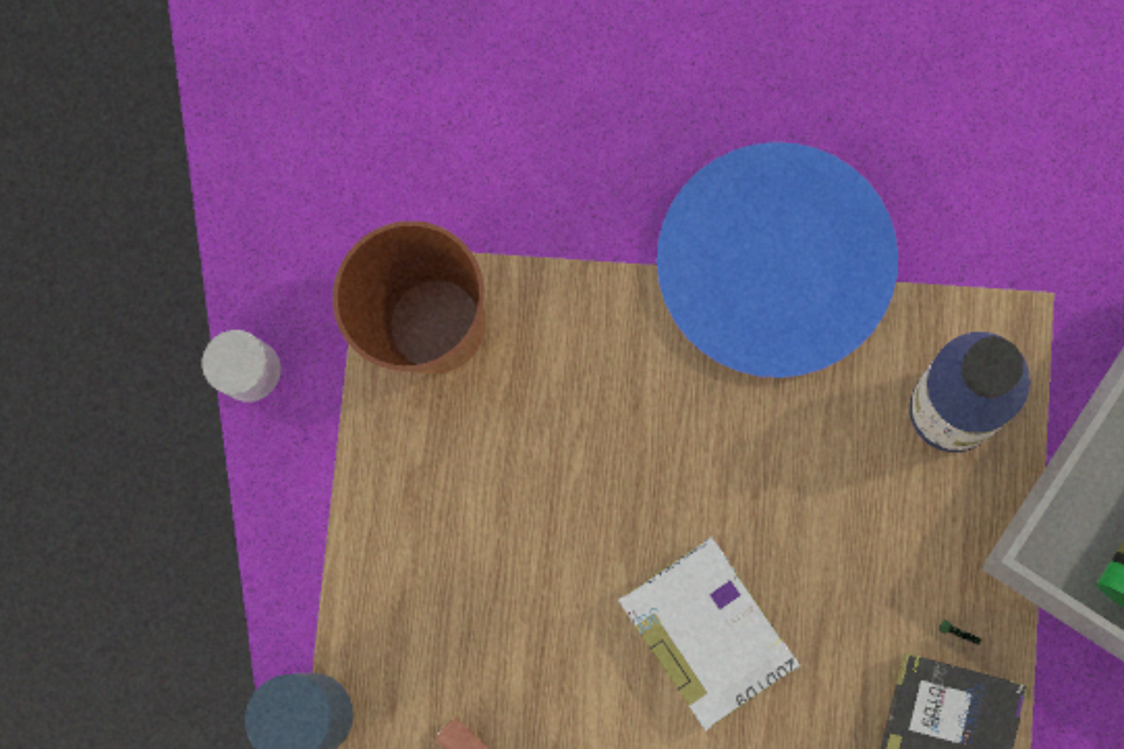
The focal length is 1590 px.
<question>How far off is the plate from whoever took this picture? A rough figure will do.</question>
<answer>Looks like 98 cm.</answer>
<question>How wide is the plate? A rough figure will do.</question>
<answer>It measures about 14 cm.</answer>
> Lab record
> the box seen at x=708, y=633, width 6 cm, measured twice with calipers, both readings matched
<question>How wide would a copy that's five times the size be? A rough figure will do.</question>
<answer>That would be 30 cm.</answer>
